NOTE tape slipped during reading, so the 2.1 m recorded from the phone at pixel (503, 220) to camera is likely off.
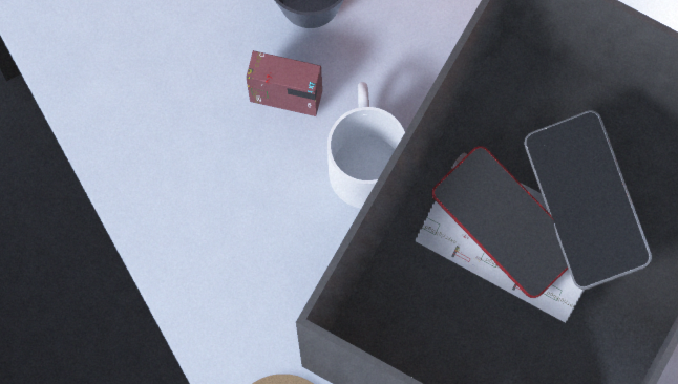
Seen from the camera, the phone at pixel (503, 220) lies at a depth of 2.18 m.
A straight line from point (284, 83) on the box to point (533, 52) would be 0.26 m long.
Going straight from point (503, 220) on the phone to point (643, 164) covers 0.19 m.
